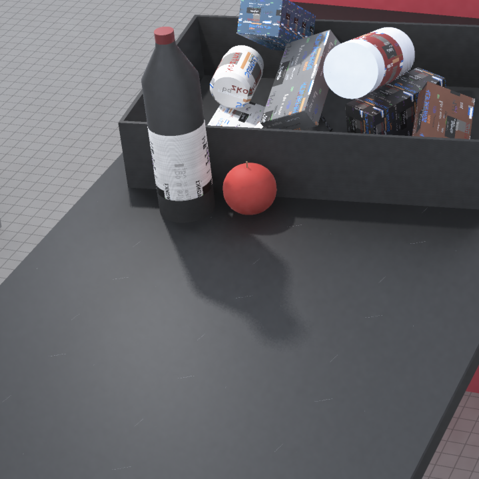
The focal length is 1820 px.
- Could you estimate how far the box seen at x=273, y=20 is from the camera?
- roughly 2.96m
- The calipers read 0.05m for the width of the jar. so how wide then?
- 0.05m
